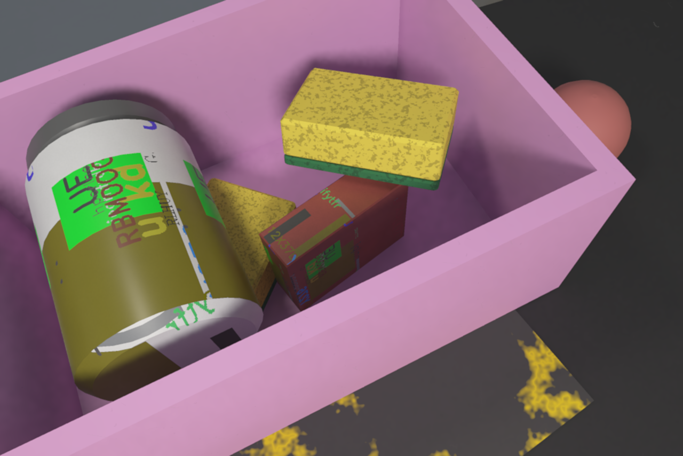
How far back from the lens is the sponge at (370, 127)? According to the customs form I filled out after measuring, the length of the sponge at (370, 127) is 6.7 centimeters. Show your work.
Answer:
Actual span ~ 6.7 cm (from the question)
Edge pixels: (286, 111), (450, 140)
Span in pixels = sqrt((450 - 286)**2 + (140 - 111)**2) = 167 px
Focal length ~ 560 px
Depth = focal length * actual span / span in pixels = 560 * 6.7 / 167 = 22.5 cm
